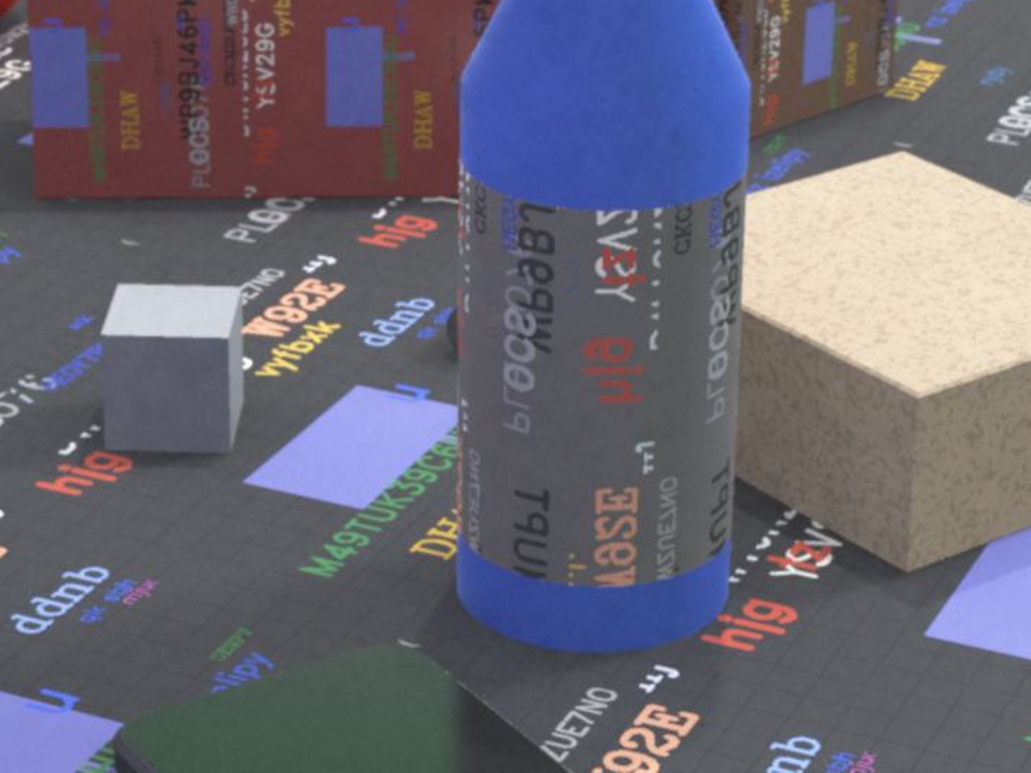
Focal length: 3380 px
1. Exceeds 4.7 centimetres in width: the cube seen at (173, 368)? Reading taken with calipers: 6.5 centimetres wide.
yes
